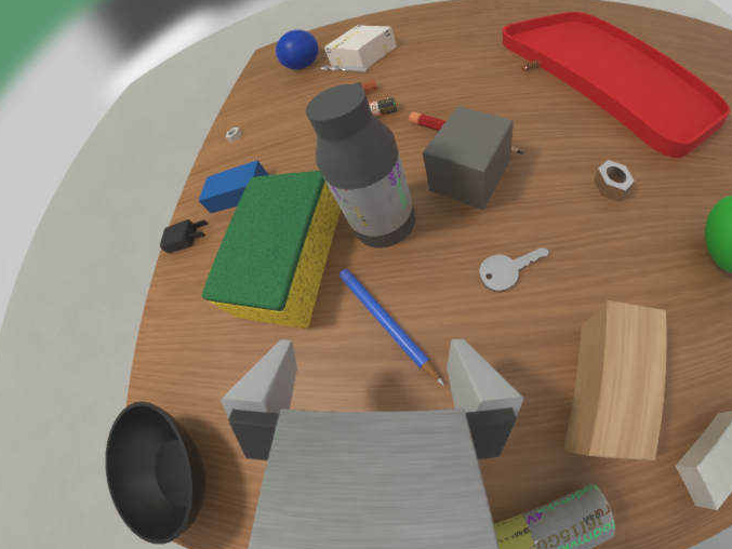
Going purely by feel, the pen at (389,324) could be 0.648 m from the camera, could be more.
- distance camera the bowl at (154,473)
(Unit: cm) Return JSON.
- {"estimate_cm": 18.5}
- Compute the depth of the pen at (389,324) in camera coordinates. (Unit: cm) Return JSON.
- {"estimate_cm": 18.8}
